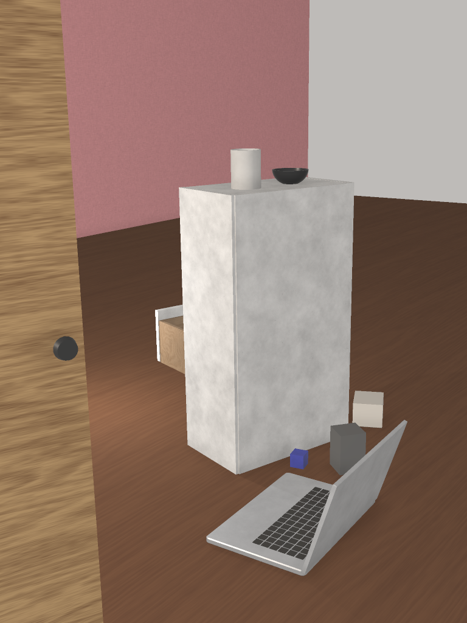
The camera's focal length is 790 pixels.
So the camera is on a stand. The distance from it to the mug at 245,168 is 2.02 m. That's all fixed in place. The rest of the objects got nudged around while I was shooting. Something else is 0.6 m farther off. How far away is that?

2.62 m

